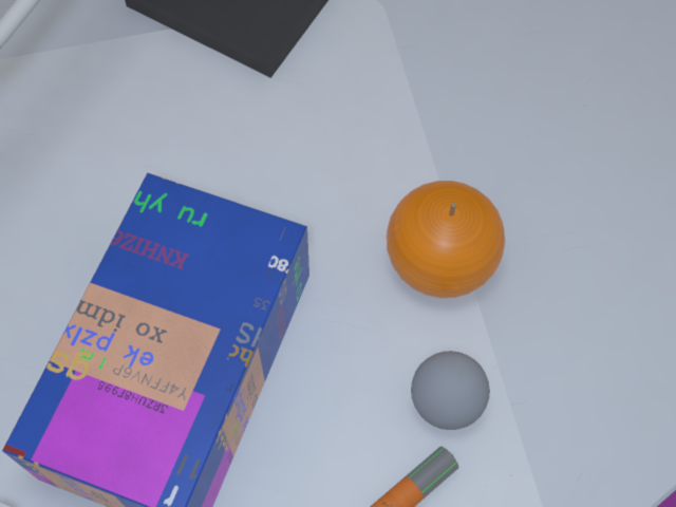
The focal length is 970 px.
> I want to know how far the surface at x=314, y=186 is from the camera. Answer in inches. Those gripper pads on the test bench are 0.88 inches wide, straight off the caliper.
22 inches, roughly.
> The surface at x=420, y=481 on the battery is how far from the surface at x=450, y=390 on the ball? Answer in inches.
My estimate is 2 inches.
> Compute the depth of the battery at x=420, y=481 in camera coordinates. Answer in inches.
The depth is 19 inches.
